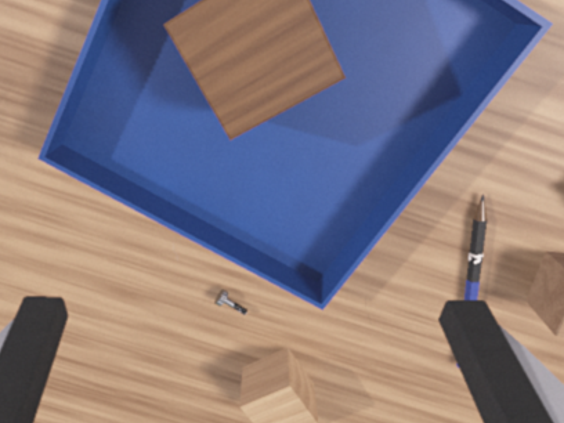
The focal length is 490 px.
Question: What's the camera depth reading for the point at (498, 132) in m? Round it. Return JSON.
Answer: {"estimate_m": 0.3}

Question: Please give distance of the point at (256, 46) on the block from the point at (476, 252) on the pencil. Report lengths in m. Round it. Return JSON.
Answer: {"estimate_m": 0.19}

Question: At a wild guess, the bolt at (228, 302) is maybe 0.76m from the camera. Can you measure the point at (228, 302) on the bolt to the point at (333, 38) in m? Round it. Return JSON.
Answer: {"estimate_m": 0.18}

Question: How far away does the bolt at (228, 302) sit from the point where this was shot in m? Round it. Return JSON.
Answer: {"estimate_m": 0.33}

